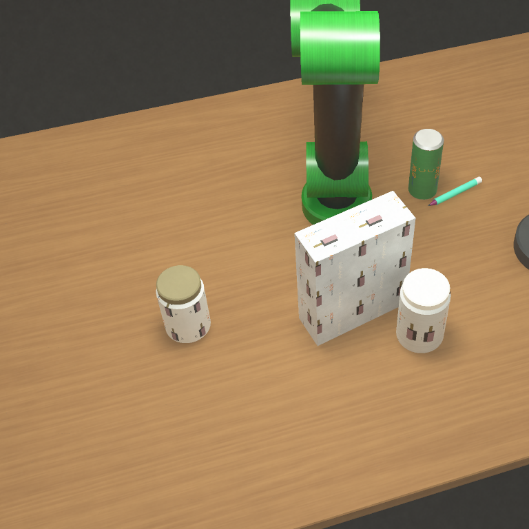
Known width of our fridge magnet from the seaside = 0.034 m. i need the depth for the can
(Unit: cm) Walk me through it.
True size ≈ 5.2 cm
Endpoints: (410, 162), (440, 165)
Size in the image = √((440 - 410)² + (165 - 162)²) = 30 px
Focal length ≈ 880 px
Depth = focal length × true size / size in the image = 880 × 5.2 / 30 = 152.5 cm
